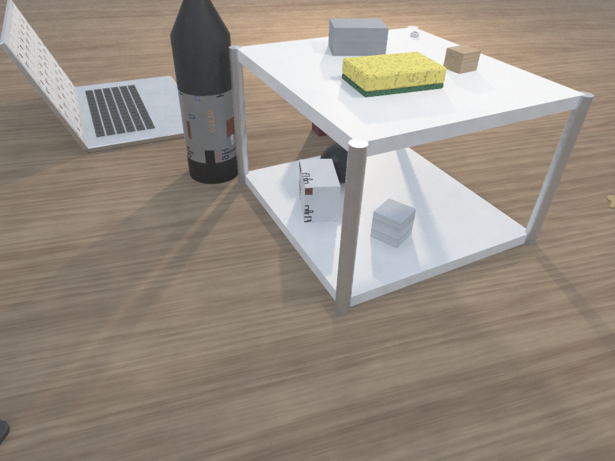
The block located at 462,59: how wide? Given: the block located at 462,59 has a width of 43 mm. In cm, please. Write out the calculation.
Physical size ≈ 4.3 cm, as given
Answer: 4.3 cm
